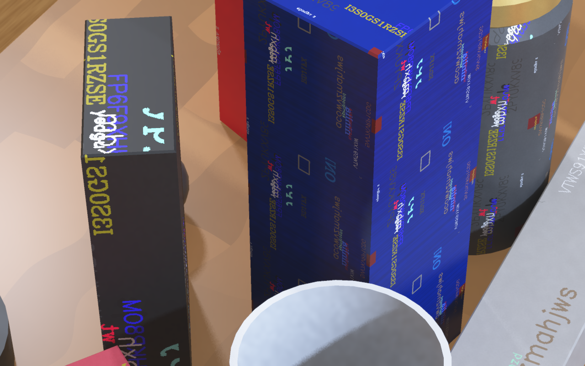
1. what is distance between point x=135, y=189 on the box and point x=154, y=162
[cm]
1.6
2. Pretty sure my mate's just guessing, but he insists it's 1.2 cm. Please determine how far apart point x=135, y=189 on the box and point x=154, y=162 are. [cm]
1.6
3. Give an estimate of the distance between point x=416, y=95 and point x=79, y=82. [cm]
32.2
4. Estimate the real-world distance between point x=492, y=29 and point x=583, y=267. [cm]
11.7
